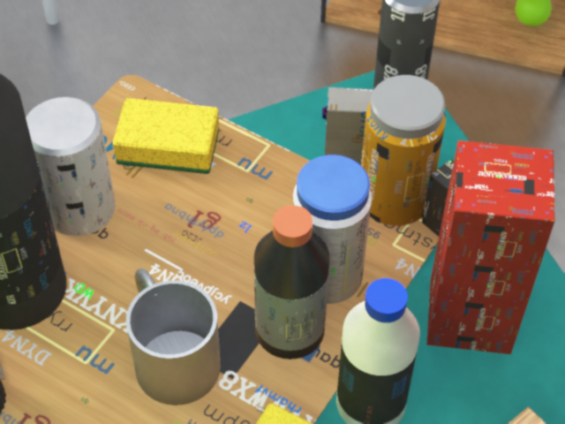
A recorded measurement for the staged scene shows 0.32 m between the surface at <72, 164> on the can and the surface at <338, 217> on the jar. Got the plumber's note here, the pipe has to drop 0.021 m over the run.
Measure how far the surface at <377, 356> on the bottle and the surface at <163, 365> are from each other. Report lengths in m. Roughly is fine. Around 0.24 m.
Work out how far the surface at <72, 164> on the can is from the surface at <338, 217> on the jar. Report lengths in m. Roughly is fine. 0.32 m.
